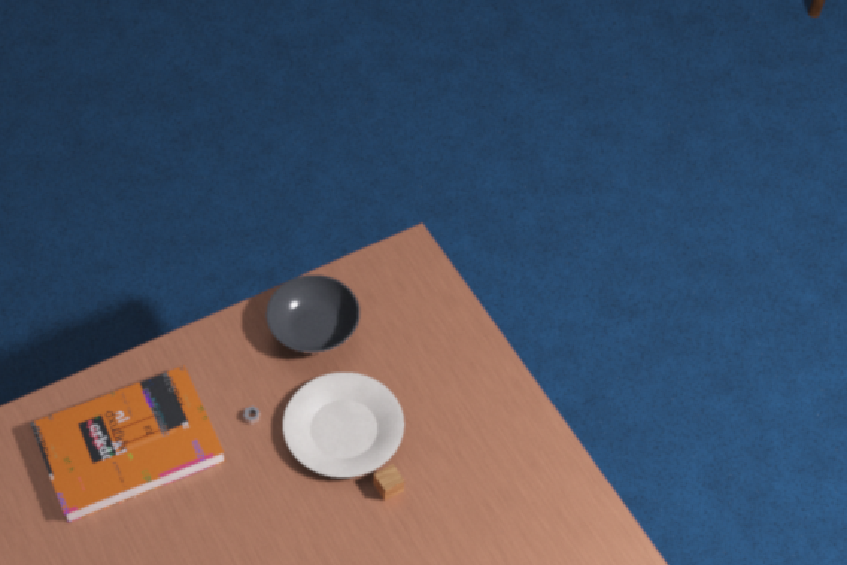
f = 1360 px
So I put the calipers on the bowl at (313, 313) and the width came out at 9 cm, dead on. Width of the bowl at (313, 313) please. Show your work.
True span ≈ 9.0 cm, as given
There's nothing to calculate: the width is 9.0 cm.
